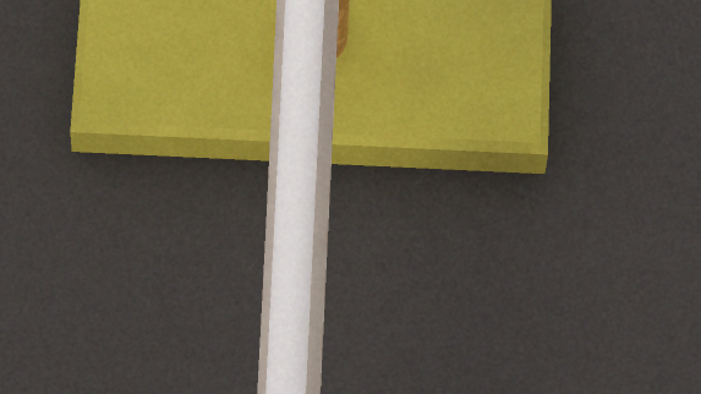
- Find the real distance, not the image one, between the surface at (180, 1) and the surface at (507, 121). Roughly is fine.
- 3 inches.
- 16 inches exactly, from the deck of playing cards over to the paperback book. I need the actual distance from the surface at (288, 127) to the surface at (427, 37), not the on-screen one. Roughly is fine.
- 13 inches.
